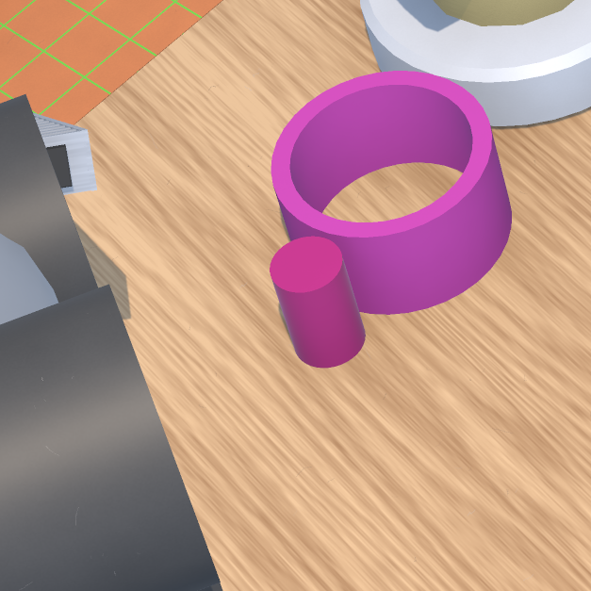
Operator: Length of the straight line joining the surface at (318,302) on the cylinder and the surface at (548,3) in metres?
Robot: approx. 0.2 meters
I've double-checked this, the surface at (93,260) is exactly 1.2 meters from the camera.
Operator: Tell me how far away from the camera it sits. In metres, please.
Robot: 1.2 meters
